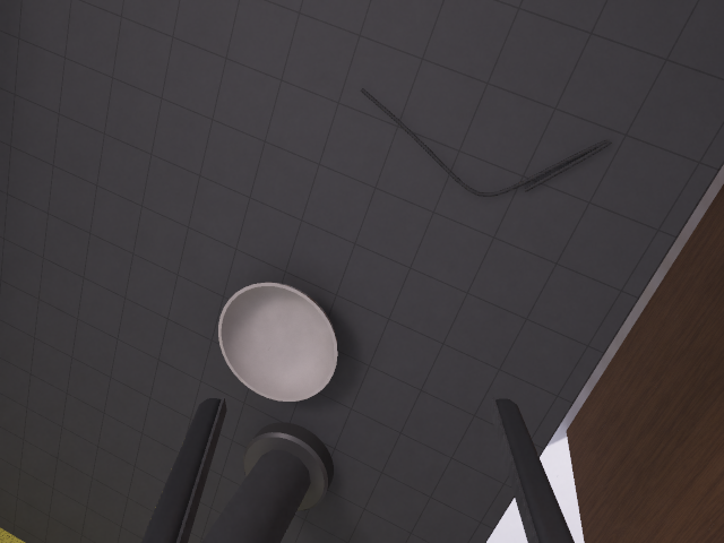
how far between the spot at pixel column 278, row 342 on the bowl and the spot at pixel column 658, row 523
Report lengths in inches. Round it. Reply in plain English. Estimated: 30 inches.
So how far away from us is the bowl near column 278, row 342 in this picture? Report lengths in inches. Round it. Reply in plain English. I'd estimate 18 inches.
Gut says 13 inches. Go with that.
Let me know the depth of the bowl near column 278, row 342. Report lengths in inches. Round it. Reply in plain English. Close to 18 inches.
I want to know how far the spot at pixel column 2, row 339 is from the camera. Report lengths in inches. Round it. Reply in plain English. The spot at pixel column 2, row 339 sits about 23 inches away.
